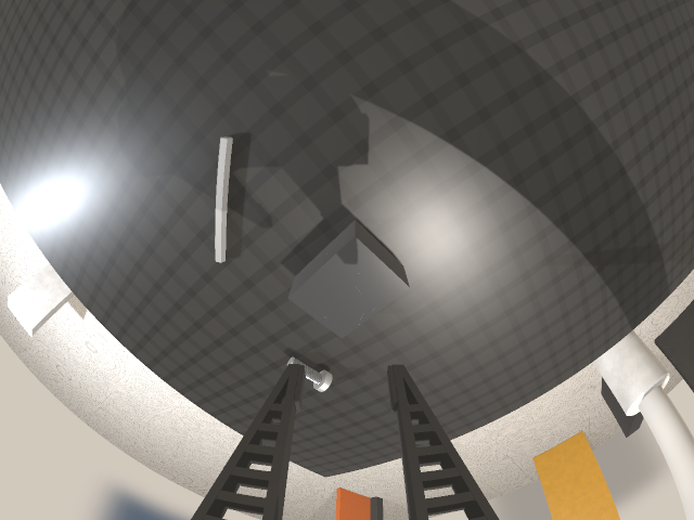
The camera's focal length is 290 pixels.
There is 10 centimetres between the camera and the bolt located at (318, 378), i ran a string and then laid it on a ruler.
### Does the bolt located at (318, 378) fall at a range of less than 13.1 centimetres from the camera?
yep

